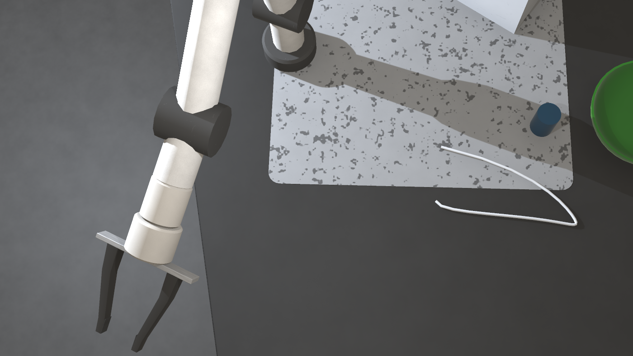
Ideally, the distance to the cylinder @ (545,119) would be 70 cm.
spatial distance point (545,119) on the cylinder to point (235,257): 47 cm.
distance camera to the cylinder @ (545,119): 110 cm.
